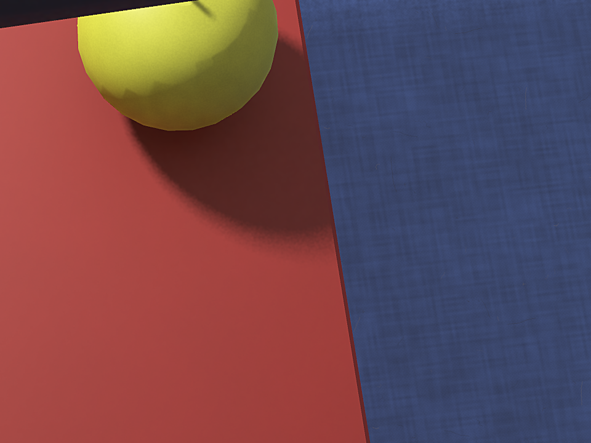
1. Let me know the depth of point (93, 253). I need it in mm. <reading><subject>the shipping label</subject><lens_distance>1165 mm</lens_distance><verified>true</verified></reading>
1087
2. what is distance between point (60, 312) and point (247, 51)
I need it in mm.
134
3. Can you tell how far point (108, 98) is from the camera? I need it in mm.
1073
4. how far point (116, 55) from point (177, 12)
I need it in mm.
31
